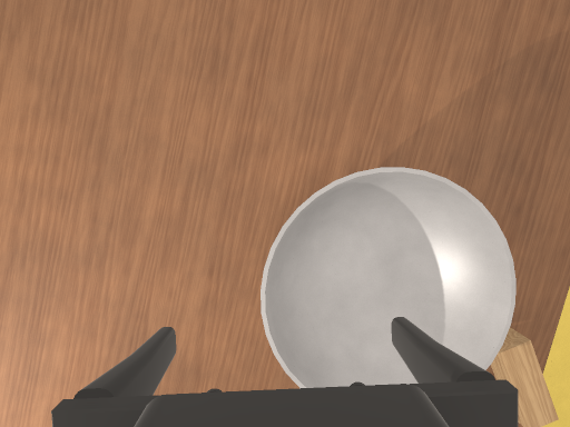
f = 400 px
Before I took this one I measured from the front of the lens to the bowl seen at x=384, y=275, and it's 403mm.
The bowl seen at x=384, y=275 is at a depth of 403mm.
